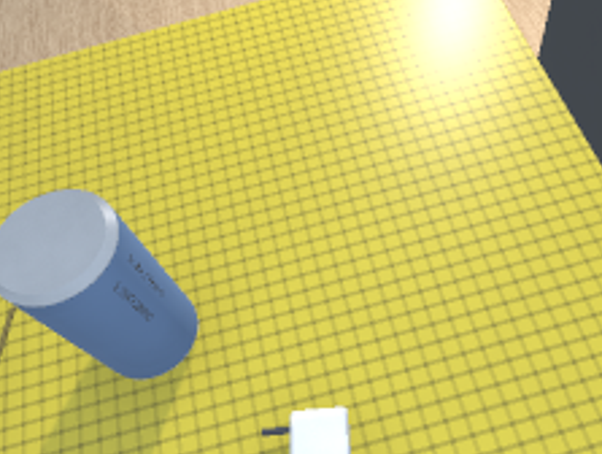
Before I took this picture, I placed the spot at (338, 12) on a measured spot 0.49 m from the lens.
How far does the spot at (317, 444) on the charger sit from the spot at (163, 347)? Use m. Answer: 0.101 m.
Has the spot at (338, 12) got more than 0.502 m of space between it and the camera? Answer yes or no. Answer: No.
